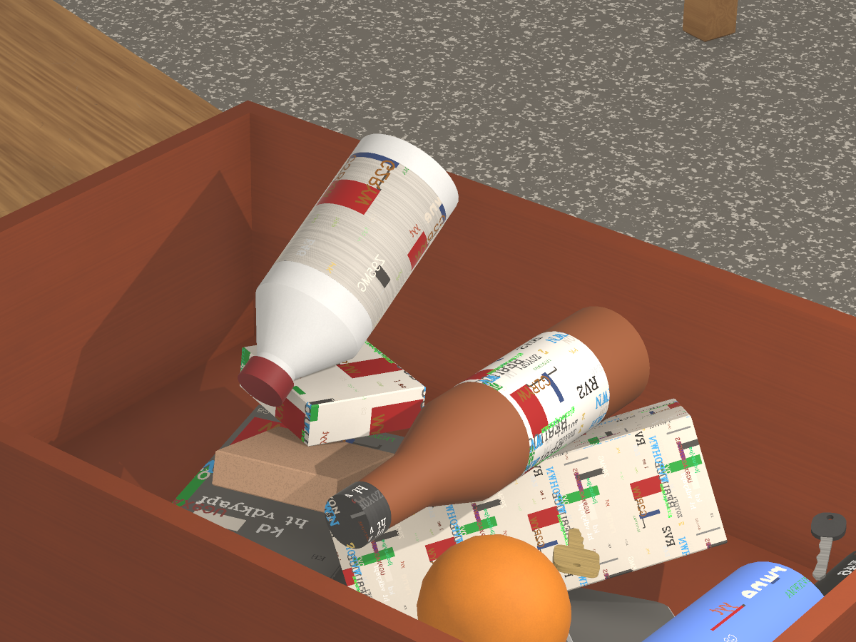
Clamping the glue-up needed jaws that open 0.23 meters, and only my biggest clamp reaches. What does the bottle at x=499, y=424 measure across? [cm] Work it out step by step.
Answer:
Distance ≈ 139.2 cm
Edge pixels: (455, 386), (514, 480)
Span in the image = √((514 - 455)² + (480 - 386)²) = 111 px
Focal length ≈ 2620 px
Real span = distance × span in the image / focal length = 139.2 × 111 / 2620 = 5.9 cm
